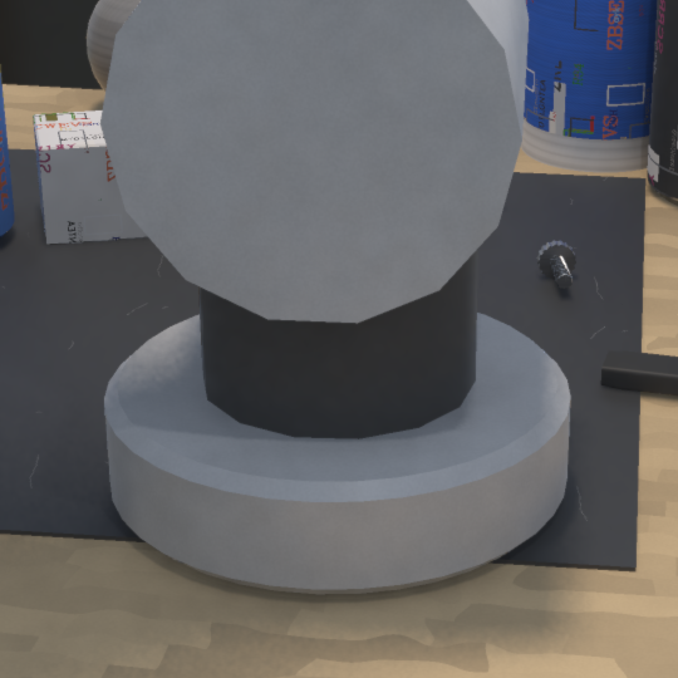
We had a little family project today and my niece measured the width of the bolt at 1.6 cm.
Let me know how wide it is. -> 1.6 cm
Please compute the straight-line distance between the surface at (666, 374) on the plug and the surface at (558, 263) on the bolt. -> 11.2 cm
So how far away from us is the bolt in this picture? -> 83.7 cm
